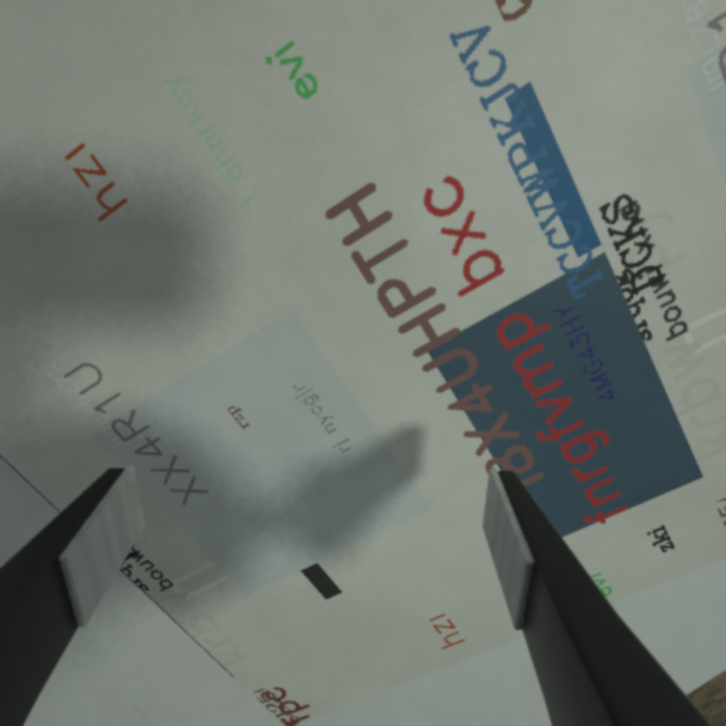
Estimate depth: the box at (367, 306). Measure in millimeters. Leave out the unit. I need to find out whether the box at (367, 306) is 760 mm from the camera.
125
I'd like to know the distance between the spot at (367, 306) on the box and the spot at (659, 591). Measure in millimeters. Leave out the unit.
165
